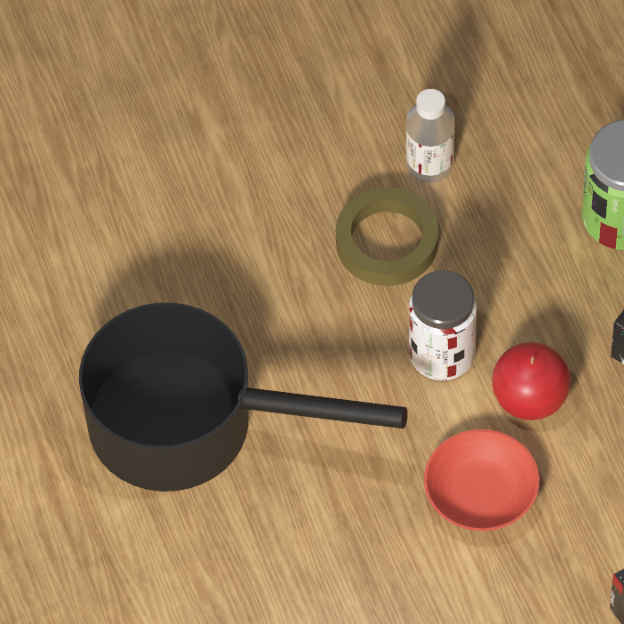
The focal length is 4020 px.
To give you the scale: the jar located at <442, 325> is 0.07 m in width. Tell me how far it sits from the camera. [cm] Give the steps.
Real size = 7.0 cm (given)
Opposite edges: (409, 325), (476, 325)
Apparent size = 476 - 409 = 67 px
Depth = focal length * real size / apparent size = 4020 * 7.0 / 67 = 420.0 cm
